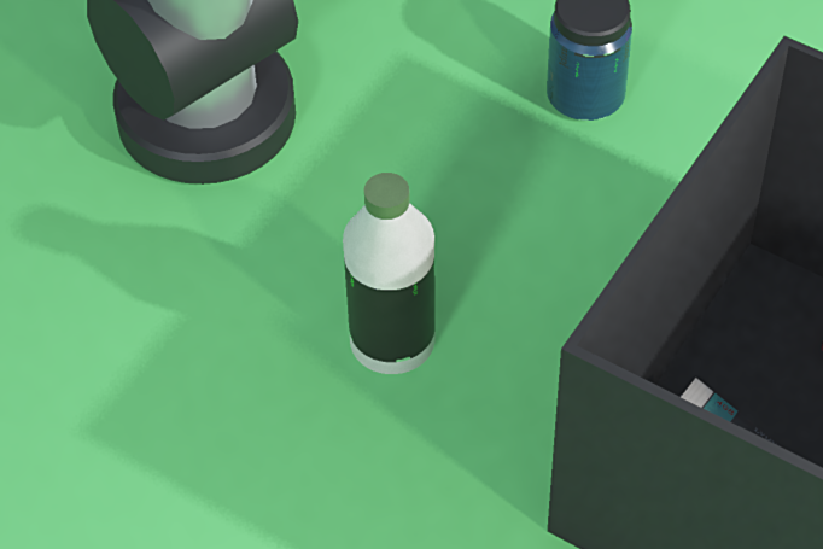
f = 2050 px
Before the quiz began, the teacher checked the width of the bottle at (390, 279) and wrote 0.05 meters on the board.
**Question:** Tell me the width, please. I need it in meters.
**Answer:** 0.05 meters.

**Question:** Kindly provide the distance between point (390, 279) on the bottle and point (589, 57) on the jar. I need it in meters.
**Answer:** 0.23 meters.

